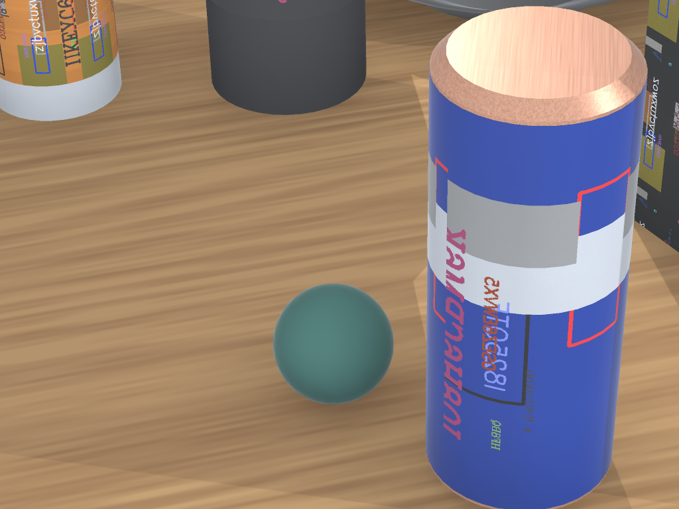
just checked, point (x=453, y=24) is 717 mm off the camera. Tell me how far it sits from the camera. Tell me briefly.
According to the information above, 717 mm.

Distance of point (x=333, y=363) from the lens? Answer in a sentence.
That's 509 mm.

